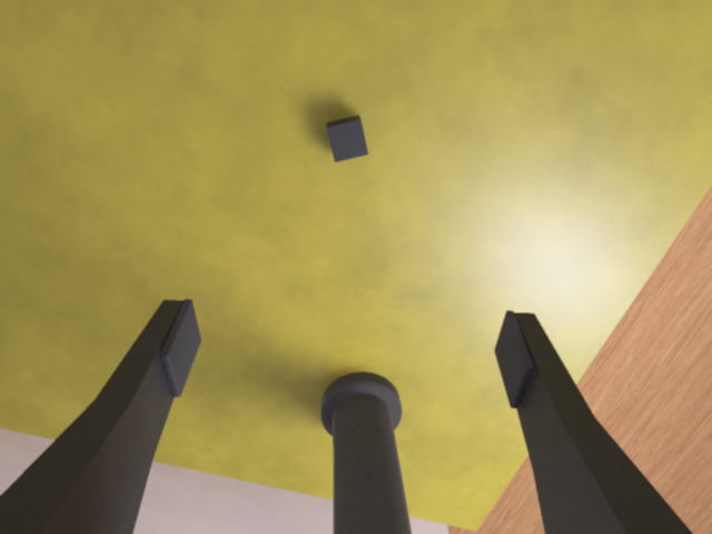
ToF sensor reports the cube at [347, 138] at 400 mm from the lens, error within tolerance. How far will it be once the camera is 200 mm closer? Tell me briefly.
It works out to 200 mm.

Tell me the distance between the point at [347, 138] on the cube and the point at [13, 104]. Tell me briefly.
281 mm

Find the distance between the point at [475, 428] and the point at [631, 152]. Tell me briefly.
It comes to 350 mm.

